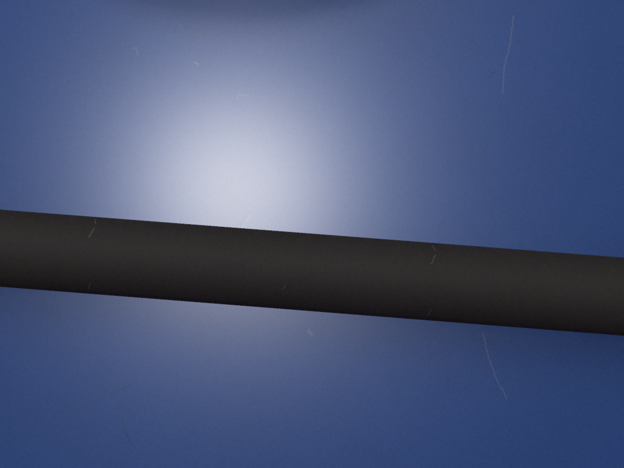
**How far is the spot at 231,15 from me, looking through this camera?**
approx. 444 millimeters

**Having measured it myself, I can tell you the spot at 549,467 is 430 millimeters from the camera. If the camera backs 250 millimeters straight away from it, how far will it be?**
680 millimeters

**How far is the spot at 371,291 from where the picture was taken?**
approx. 412 millimeters

